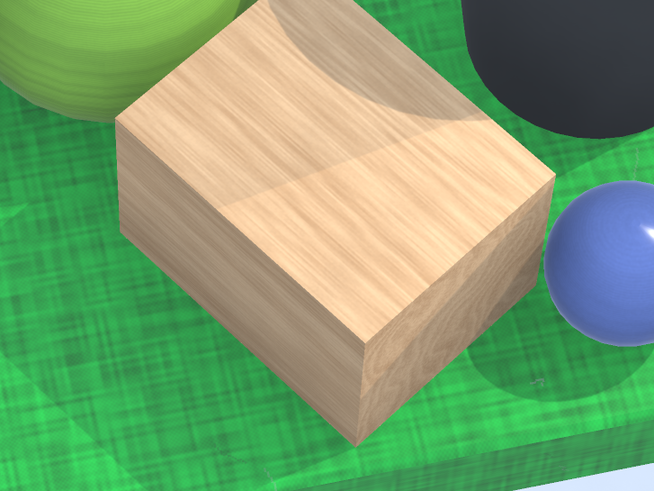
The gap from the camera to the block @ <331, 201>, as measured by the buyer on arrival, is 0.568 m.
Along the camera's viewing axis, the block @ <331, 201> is 0.568 m out.
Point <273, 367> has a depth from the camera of 0.595 m.
